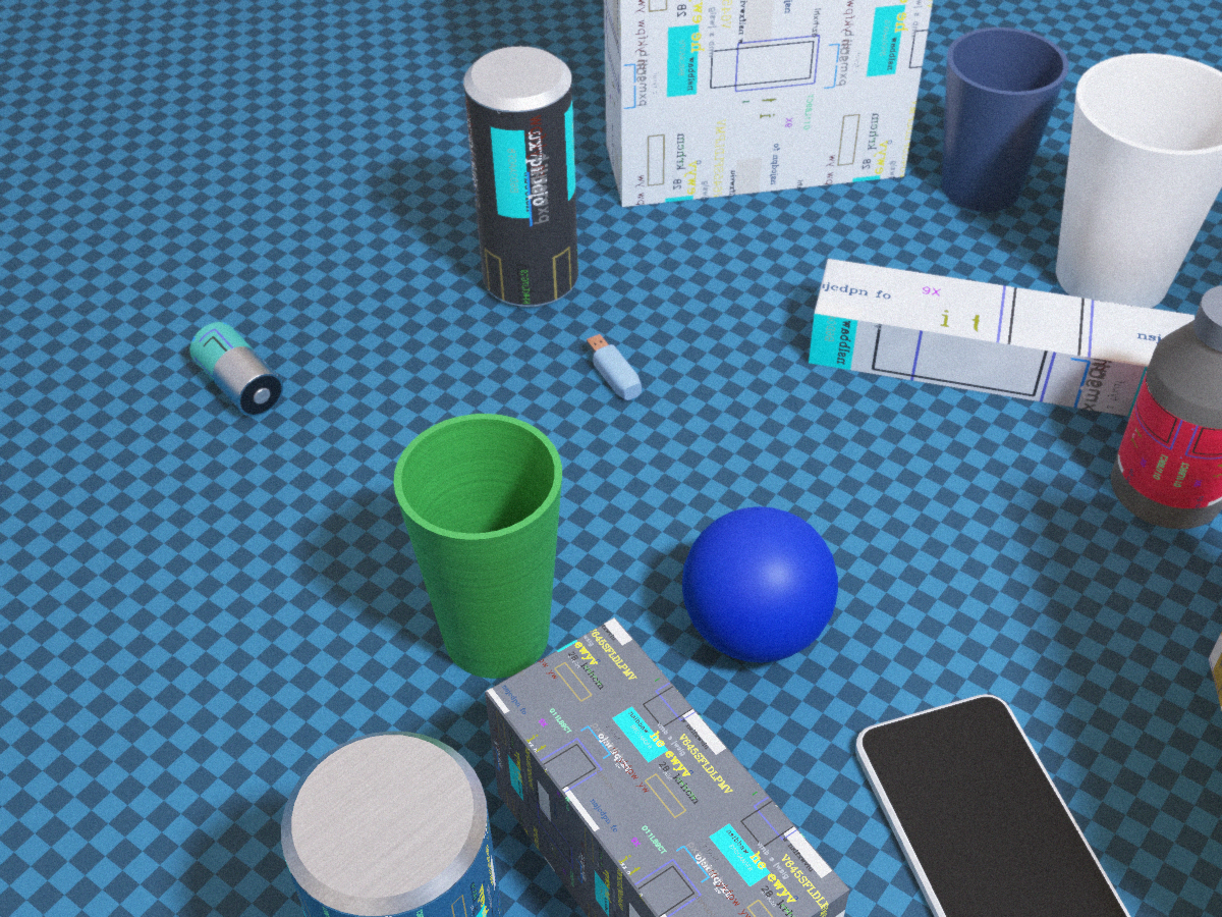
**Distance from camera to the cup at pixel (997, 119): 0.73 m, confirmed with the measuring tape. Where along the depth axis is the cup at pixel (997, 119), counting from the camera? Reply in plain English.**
The distance from the camera to the cup at pixel (997, 119) is 0.73 m.

